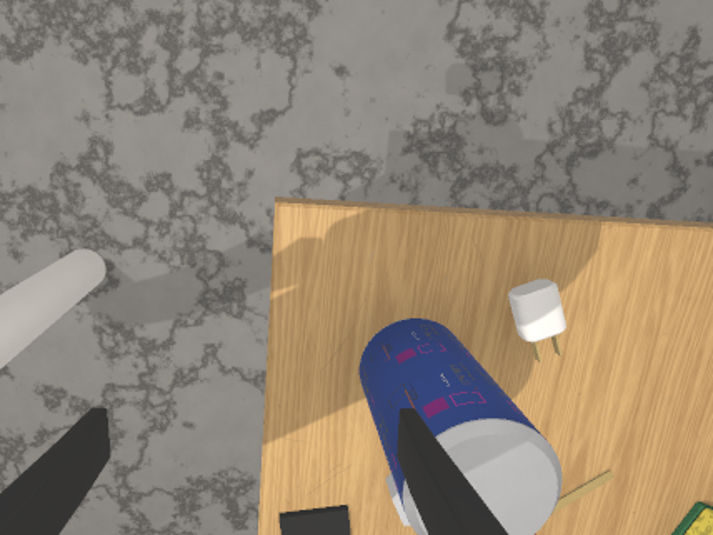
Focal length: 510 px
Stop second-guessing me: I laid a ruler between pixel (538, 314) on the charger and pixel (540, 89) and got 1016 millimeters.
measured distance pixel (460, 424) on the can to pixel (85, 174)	1121 millimeters
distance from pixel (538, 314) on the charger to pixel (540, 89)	1016 millimeters
